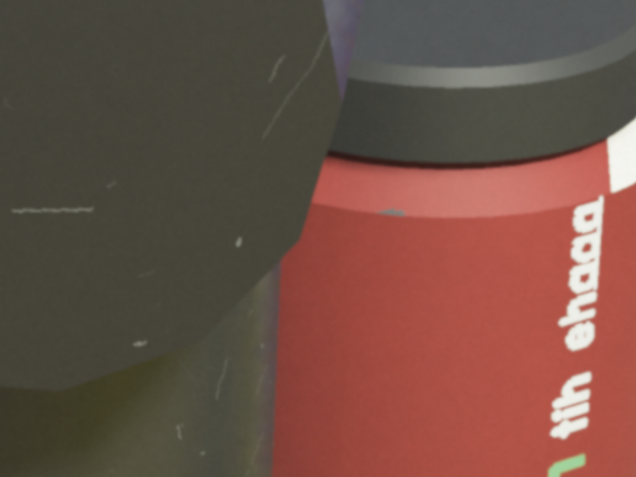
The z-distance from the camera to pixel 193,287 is 58.2 cm.
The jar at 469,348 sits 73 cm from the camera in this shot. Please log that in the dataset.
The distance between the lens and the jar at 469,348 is 73 cm.
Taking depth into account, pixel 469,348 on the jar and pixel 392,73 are 4.1 cm apart.
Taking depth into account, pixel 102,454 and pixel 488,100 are 12.9 cm apart.
